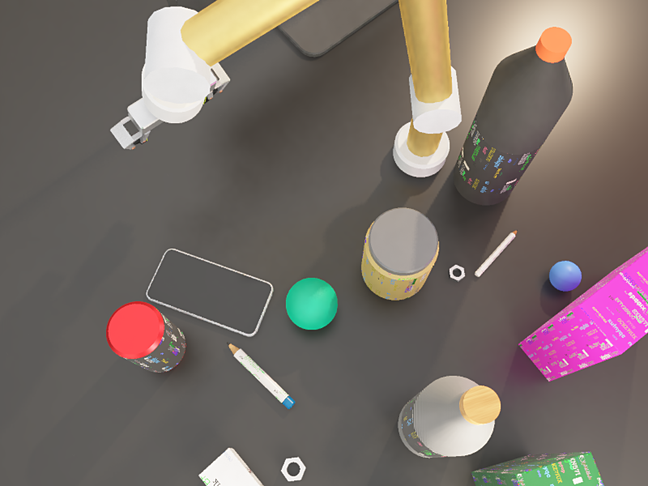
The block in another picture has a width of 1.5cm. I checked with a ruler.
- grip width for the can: 6.3cm
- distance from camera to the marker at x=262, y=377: 80.6cm
